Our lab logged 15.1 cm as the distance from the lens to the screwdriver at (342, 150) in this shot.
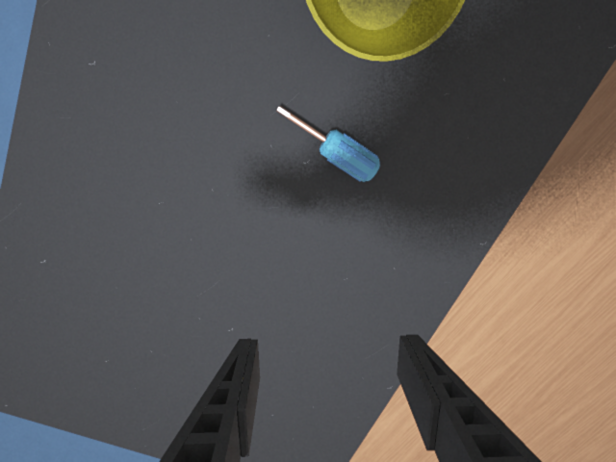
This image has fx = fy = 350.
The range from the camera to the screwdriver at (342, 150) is 15.1 cm.
